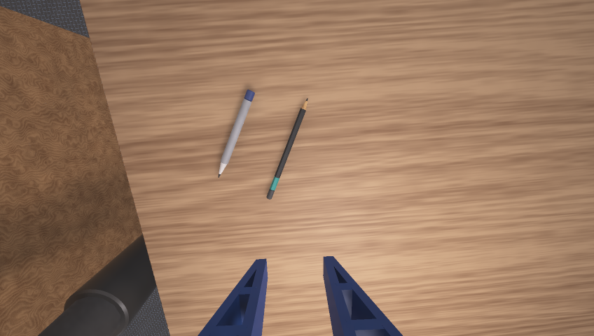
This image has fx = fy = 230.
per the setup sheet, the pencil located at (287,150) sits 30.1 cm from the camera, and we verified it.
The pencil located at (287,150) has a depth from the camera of 30.1 cm.
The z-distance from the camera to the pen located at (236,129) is 28.9 cm.
